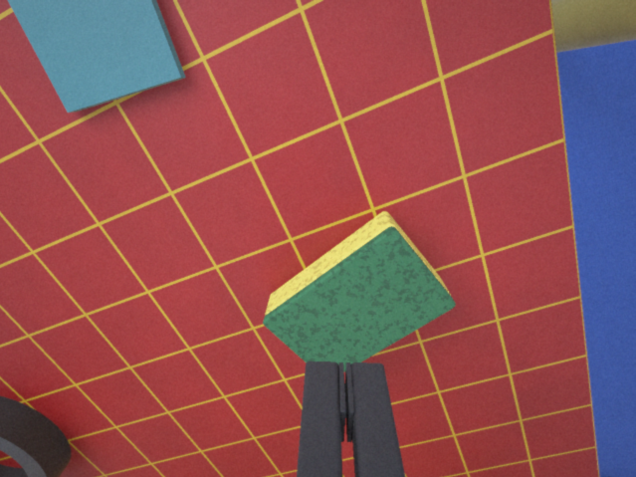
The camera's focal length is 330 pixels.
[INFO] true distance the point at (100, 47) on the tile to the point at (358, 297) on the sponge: 16.2 cm
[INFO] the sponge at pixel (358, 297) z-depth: 16.5 cm
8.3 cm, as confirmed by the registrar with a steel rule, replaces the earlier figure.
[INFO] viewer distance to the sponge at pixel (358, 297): 8.3 cm
